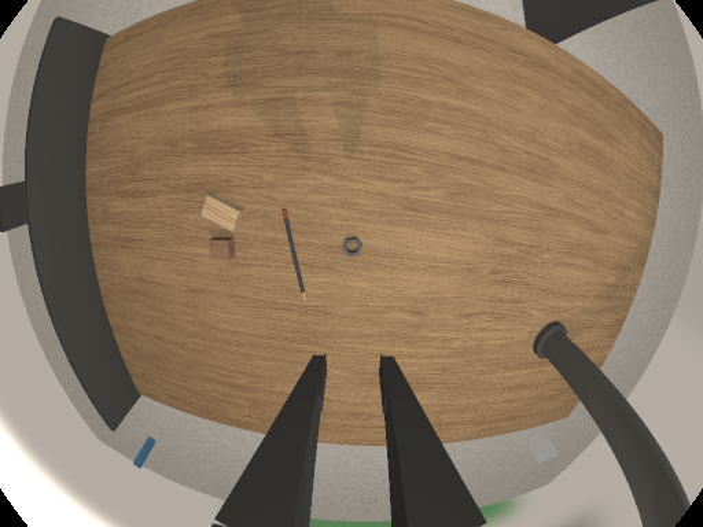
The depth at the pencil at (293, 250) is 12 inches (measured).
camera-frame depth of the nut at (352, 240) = 11.6 inches
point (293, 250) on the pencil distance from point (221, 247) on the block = 3.6 inches
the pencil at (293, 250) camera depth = 12 inches
